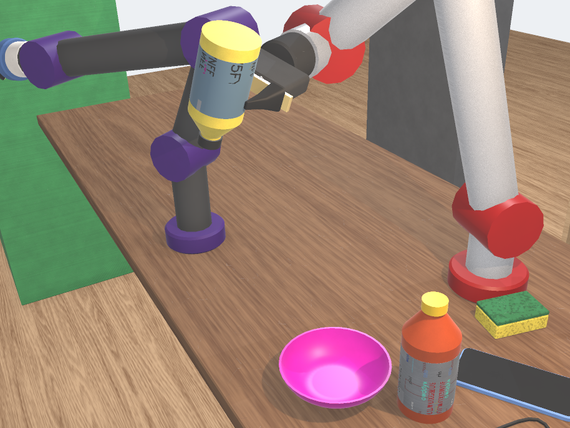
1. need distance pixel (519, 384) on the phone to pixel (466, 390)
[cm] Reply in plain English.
It's about 6.7 cm.
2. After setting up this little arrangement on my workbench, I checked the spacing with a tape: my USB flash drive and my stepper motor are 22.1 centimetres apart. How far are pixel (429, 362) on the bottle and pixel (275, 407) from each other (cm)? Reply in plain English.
I'd say 20.6 cm.
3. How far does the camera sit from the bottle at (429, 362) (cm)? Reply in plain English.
Depth: 71.5 cm.
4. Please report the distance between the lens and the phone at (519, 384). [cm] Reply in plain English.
Somewhere near 80.2 cm.
